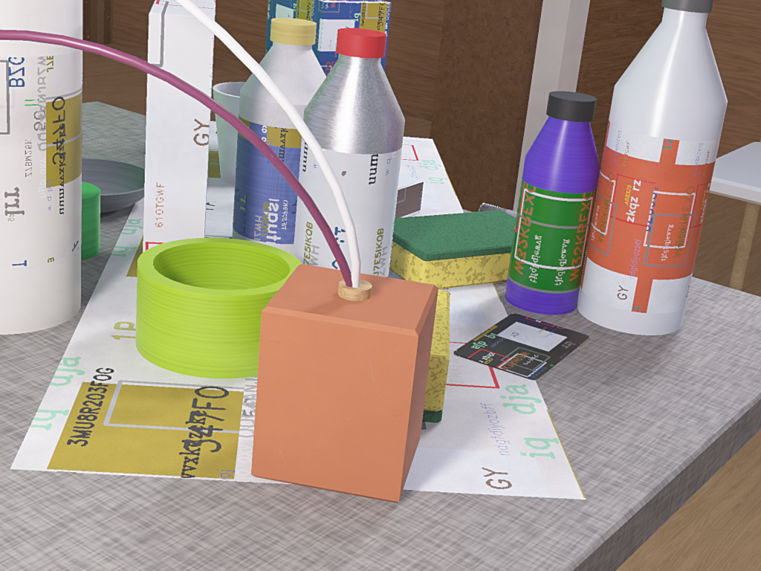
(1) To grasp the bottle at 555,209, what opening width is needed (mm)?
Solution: Width-wise, the bottle at 555,209 comes in at 48 mm.
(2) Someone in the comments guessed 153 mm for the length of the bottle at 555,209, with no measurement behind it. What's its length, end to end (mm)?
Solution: The true length of the bottle at 555,209, not its pixel size, is 144 mm.
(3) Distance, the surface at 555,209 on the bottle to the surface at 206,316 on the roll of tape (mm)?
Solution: The segment joining the surface at 555,209 on the bottle and the surface at 206,316 on the roll of tape has a length of 245 mm.
